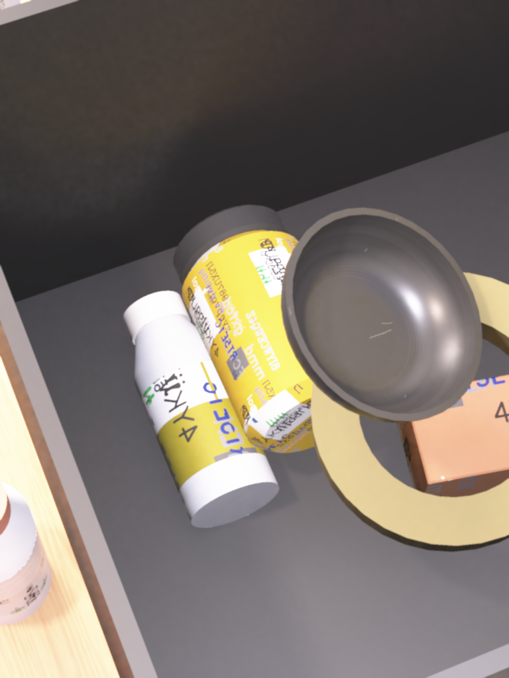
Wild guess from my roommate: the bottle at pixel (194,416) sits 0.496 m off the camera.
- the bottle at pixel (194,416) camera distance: 0.71 m
